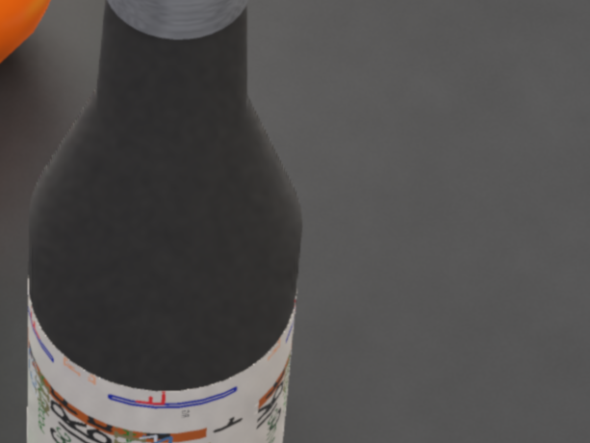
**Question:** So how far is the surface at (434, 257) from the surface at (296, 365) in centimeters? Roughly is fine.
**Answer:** The segment joining the surface at (434, 257) and the surface at (296, 365) has a length of 5 centimeters.

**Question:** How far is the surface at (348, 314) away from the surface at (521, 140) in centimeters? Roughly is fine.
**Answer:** The 3D distance between the surface at (348, 314) and the surface at (521, 140) comes to 8 centimeters.

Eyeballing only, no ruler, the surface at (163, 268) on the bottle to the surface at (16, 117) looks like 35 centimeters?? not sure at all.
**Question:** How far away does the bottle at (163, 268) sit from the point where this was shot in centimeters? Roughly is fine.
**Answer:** The distance from the camera to the bottle at (163, 268) is 80 centimeters.

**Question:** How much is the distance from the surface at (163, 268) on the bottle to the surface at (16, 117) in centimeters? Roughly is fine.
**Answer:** The segment joining the surface at (163, 268) on the bottle and the surface at (16, 117) has a length of 23 centimeters.

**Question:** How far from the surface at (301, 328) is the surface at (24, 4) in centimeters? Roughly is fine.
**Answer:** The surface at (24, 4) and the surface at (301, 328) are 11 centimeters apart.

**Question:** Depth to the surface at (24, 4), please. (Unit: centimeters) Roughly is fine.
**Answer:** Measured from the camera, the surface at (24, 4) is 100 centimeters away.

